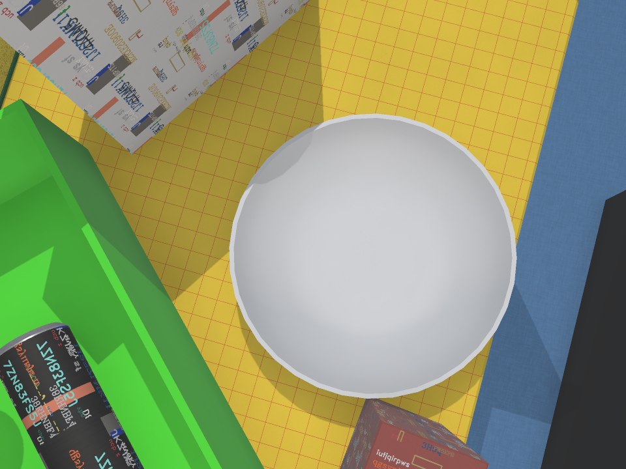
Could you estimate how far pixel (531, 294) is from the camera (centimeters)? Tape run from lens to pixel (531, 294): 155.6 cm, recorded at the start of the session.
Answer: 155.6
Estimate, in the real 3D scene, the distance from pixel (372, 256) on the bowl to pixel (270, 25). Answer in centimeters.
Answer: 19.9
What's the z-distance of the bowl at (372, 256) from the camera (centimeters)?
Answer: 57.9
